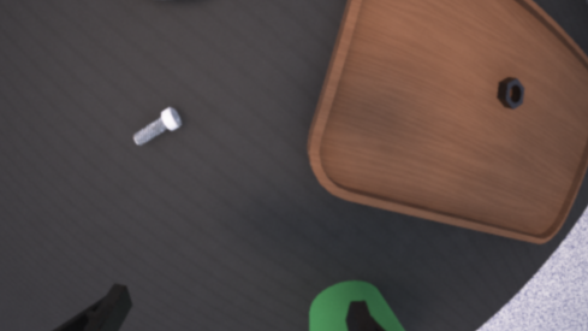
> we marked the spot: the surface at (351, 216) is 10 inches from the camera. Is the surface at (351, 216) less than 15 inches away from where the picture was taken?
Yes
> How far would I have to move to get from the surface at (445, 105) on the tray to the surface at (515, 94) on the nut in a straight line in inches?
3 inches
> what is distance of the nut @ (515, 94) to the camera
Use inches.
9 inches
